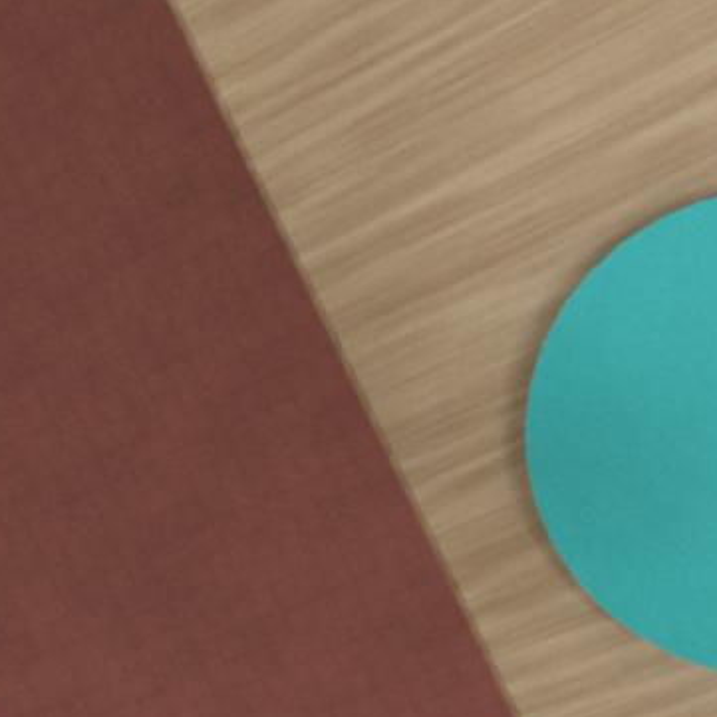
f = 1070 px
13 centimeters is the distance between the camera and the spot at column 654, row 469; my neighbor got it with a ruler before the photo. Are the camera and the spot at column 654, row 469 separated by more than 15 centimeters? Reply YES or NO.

NO

